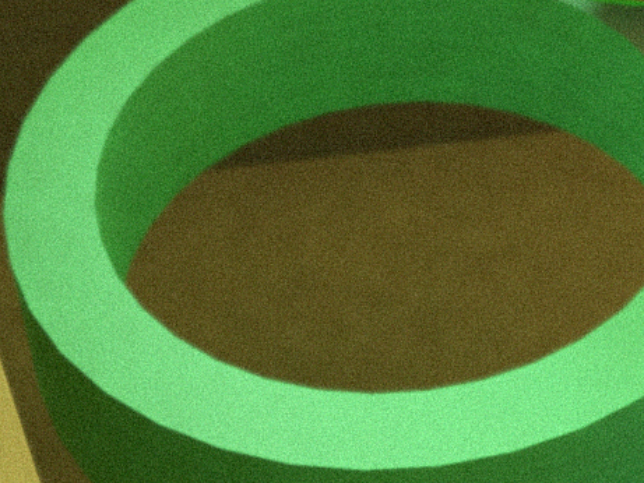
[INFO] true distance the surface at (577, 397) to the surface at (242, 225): 135 millimeters.
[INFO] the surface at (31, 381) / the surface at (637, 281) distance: 99 millimeters.
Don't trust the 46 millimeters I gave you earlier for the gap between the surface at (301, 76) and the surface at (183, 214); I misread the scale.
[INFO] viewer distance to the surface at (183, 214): 472 millimeters.
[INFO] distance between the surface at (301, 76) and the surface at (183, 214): 67 millimeters.
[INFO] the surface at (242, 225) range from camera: 471 millimeters.
